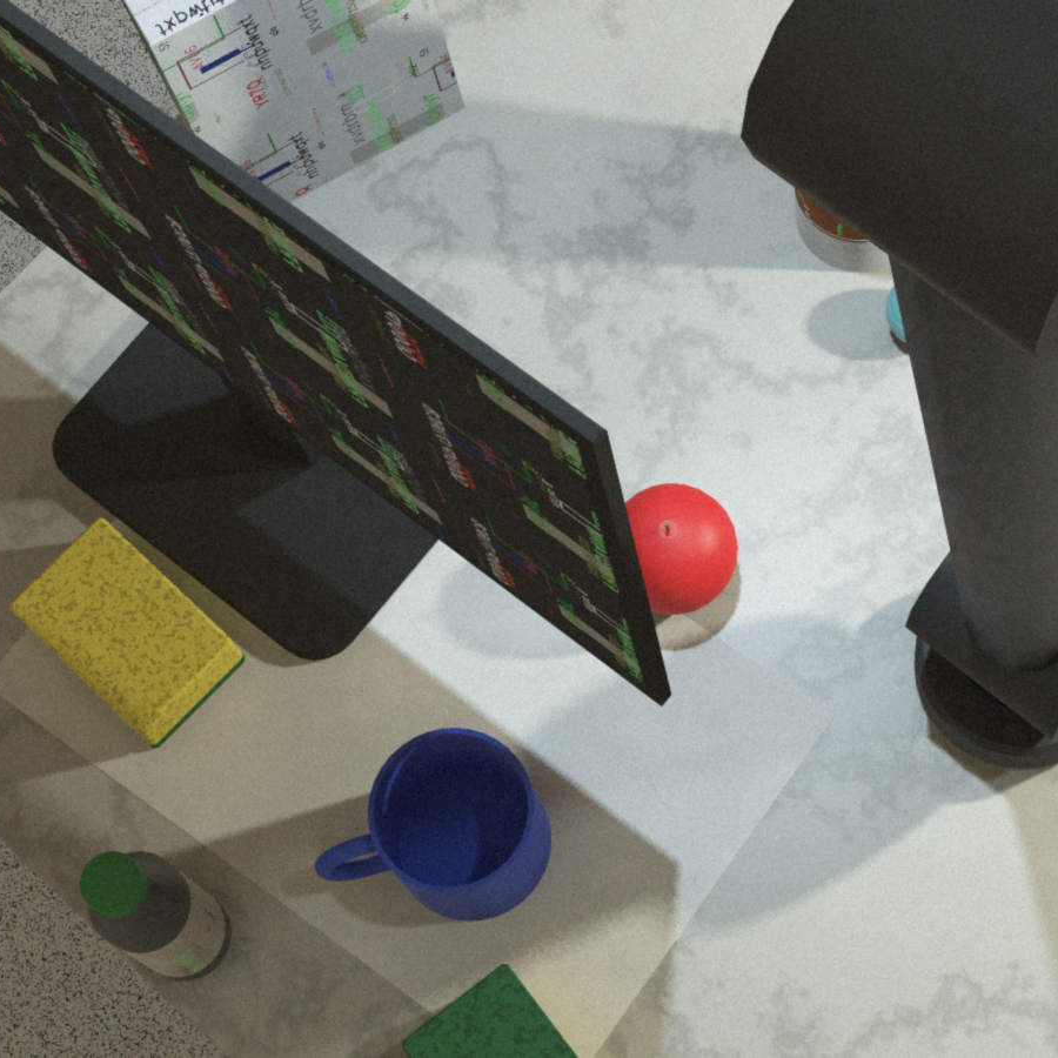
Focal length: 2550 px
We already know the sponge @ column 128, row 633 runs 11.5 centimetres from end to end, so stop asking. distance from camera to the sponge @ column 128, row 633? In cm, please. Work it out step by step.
Real span = 11.5 cm, as given
Opposite edges: (54, 559), (201, 703)
Span in the image = sqrt((201 - 54)**2 + (703 - 559)**2) = 206 px
Depth = focal length * real span / span in the image = 2550 * 11.5 / 206 = 142.4 cm
